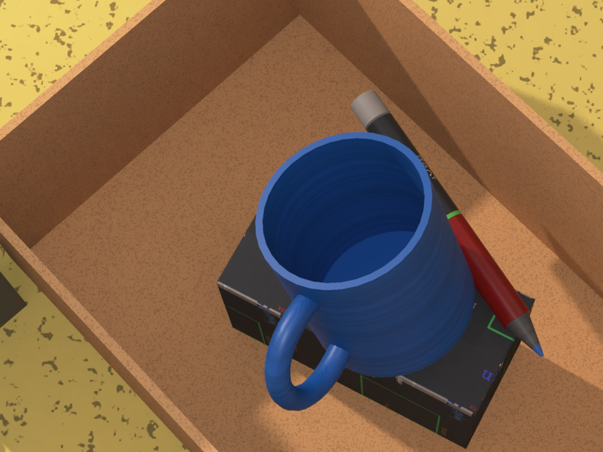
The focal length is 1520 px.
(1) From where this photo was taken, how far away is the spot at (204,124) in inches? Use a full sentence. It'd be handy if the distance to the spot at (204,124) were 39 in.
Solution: Seen from the camera, the spot at (204,124) lies at a depth of 30.8 in.
